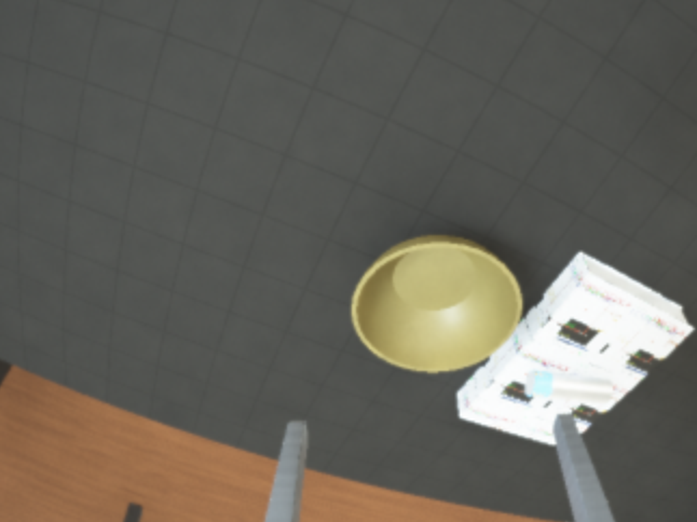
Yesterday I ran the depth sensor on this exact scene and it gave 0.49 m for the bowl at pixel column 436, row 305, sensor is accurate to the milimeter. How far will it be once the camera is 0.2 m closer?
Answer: 0.29 m.
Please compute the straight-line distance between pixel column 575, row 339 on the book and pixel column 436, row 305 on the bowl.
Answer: 0.136 m.
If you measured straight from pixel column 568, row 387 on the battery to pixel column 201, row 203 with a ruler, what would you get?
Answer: 0.38 m.
